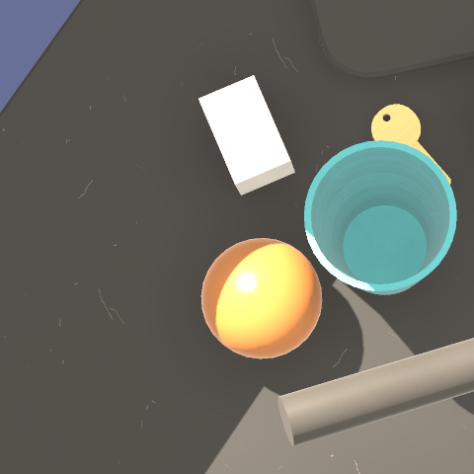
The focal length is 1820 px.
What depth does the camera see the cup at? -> 0.89 m
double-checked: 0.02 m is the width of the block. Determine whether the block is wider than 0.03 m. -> No
